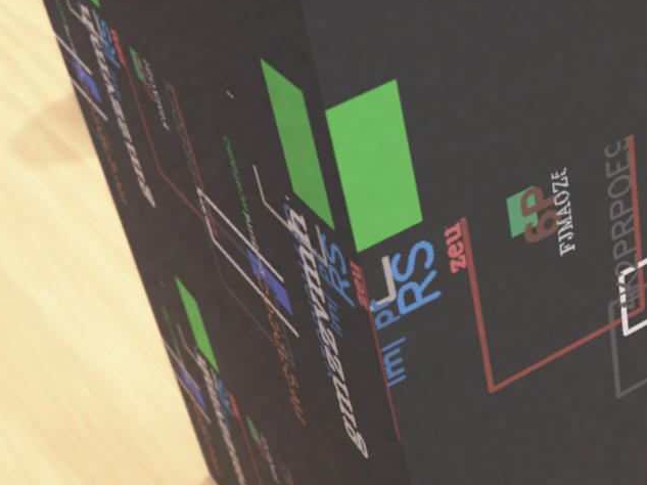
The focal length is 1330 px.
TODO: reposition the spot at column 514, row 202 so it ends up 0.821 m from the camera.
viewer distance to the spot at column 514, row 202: 0.178 m
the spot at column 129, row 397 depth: 0.417 m
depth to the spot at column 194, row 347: 0.311 m
